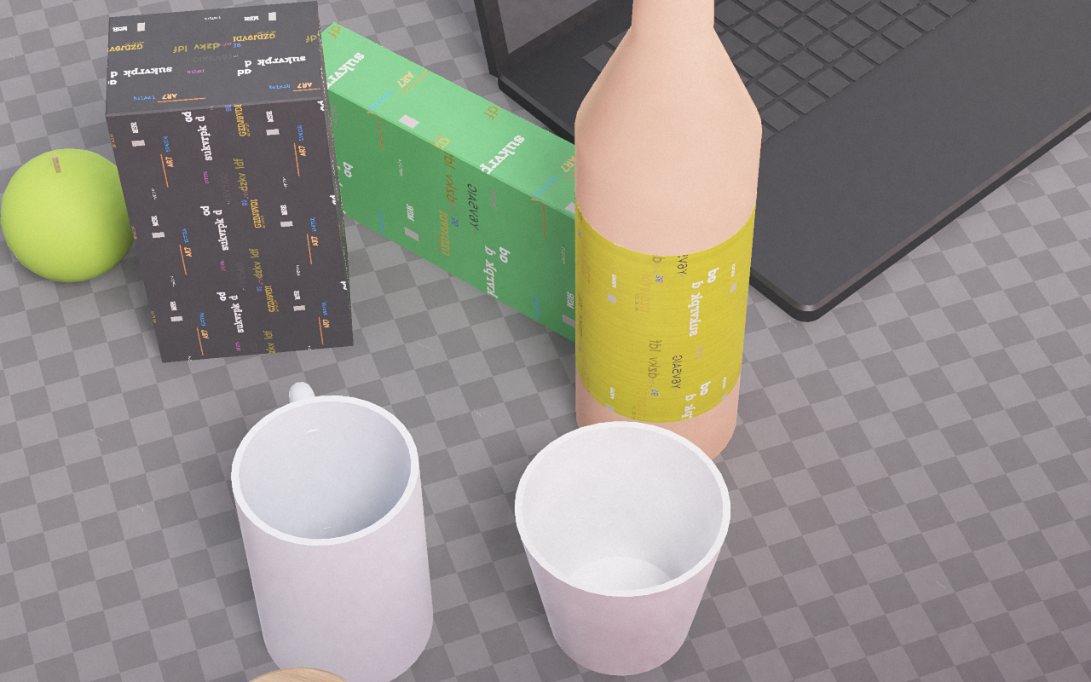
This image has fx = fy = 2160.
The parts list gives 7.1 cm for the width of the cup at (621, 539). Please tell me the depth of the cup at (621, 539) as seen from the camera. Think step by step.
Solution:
Real size ≈ 7.1 cm (as stated)
Edge pixels: (533, 576), (730, 510)
Apparent size = √((730 − 533)² + (576 − 510)²) = 208 px
Distance = focal length × real size ÷ apparent size = 2160 × 7.1 ÷ 208 = 73.7 cm
